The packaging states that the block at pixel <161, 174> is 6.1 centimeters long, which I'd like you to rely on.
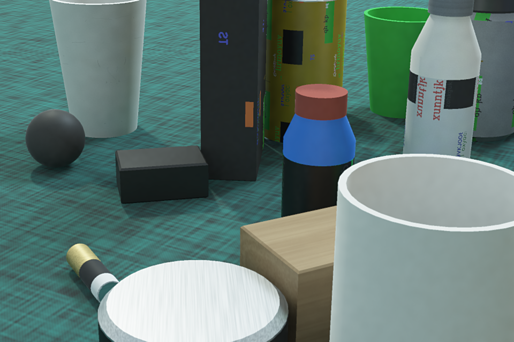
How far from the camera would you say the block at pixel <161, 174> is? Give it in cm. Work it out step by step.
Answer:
Physical span = 6.1 cm (your figure)
Opposite edges: (116, 177), (208, 171)
Apparent span = √((208 - 116)² + (177 - 171)²) = 92 px
Focal length ≈ 850 px
Distance = focal length · physical span / apparent span = 850 · 6.1 / 92 = 56.4 cm
